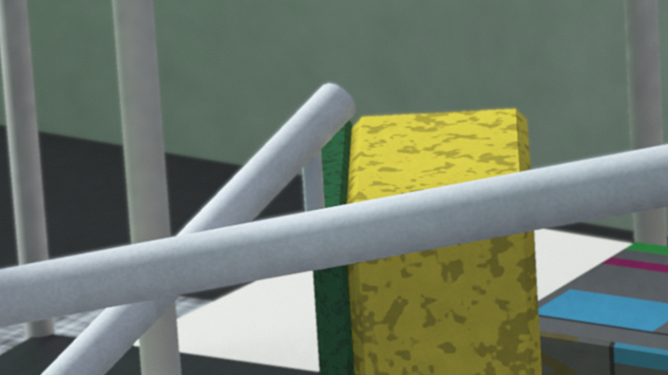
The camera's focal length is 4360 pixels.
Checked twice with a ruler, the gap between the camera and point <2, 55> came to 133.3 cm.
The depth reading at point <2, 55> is 133.3 cm.
